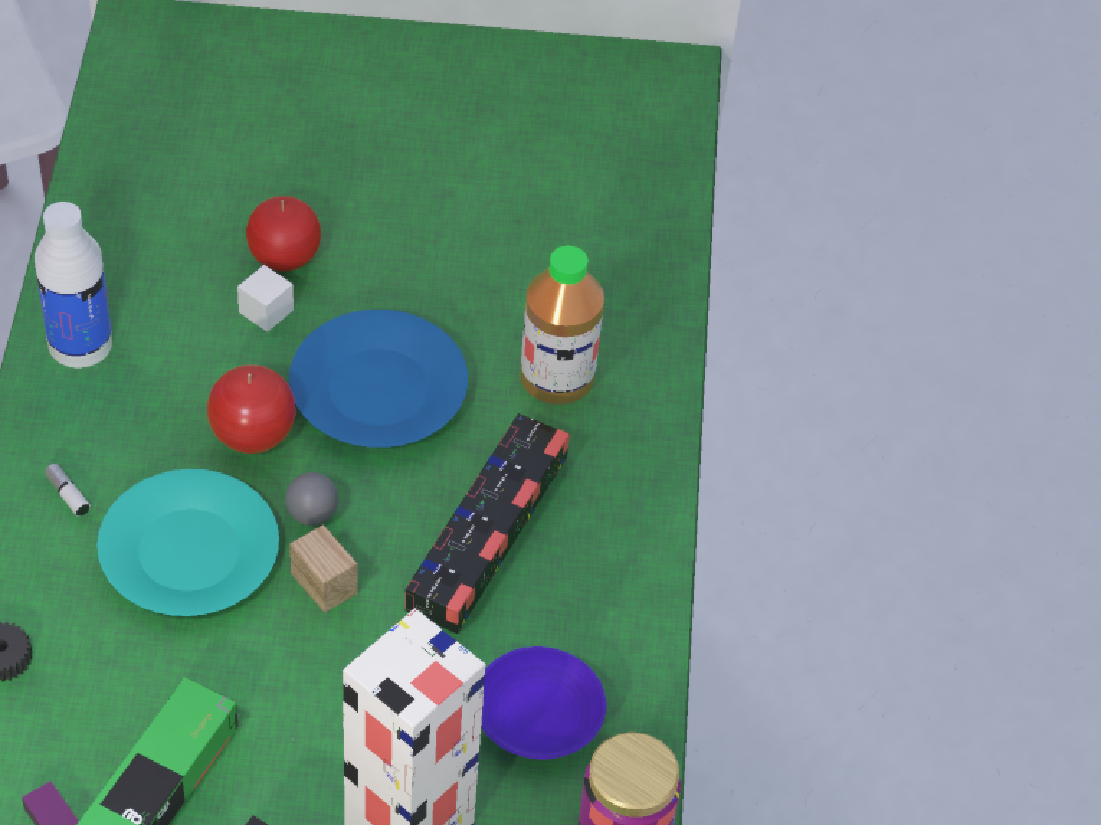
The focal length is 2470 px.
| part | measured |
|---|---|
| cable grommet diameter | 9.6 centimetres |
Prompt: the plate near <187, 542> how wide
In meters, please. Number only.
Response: 0.14

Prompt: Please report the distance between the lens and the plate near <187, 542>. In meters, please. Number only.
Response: 1.98

